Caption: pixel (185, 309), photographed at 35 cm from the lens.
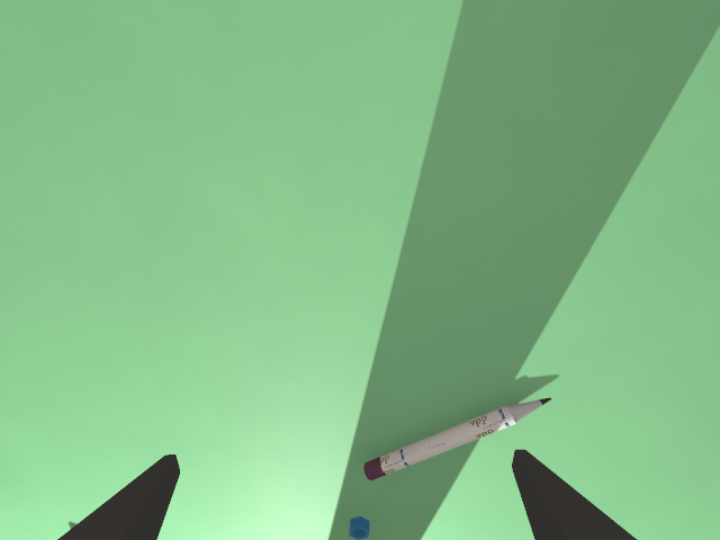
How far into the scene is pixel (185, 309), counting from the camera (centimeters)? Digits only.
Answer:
35
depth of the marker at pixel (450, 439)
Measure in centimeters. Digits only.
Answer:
38
